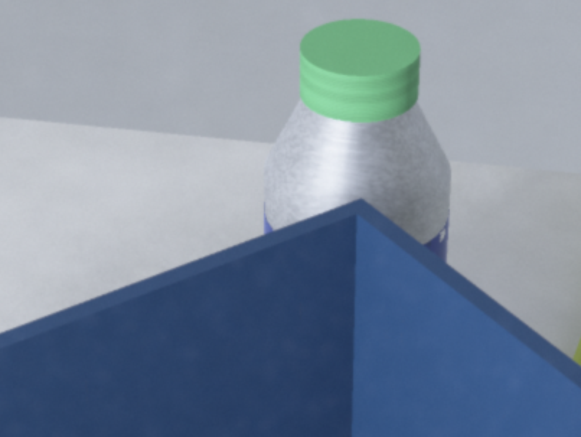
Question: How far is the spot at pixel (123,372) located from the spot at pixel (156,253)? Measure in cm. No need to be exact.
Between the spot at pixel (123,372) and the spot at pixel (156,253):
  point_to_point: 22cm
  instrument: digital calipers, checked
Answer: 22cm

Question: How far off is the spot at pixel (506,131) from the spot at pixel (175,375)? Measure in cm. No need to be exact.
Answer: 166cm

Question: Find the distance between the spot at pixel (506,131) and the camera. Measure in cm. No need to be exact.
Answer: 202cm

